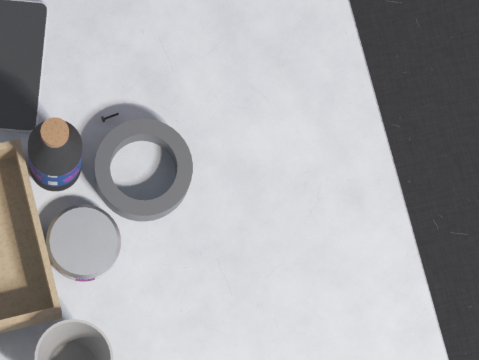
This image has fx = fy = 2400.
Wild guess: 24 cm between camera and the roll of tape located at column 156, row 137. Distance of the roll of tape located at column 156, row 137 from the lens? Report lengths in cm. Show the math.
Actual span ≈ 11.0 cm
Endpoints: (95, 166), (192, 173)
Apparent span = sqrt((192 - 95)^2 + (173 - 166)^2) = 97 px
Distance = focal length * actual span / apparent span = 2400 * 11.0 / 97 = 272.2 cm
